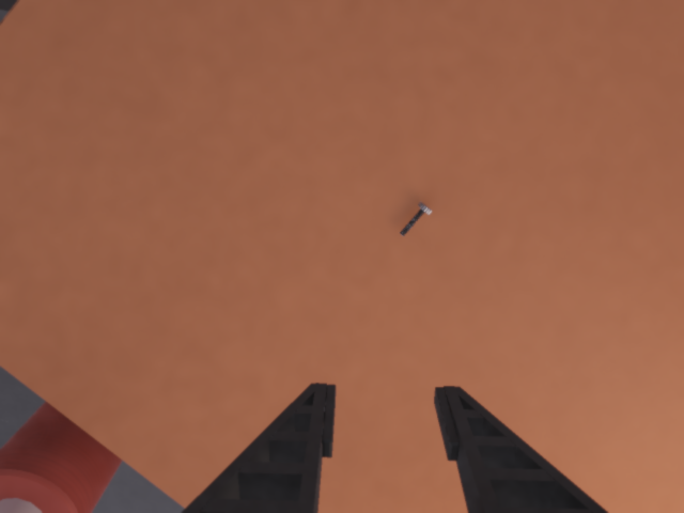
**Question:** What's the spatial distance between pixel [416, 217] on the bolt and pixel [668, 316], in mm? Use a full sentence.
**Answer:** The straight-line distance between pixel [416, 217] on the bolt and pixel [668, 316] is 188 millimetres.

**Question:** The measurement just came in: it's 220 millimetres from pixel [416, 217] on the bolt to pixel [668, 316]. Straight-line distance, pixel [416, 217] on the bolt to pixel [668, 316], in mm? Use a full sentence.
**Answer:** From pixel [416, 217] on the bolt to pixel [668, 316] it is 220 millimetres.

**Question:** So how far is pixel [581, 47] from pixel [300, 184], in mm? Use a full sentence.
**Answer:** A string stretched from pixel [581, 47] to pixel [300, 184] would measure 207 millimetres.

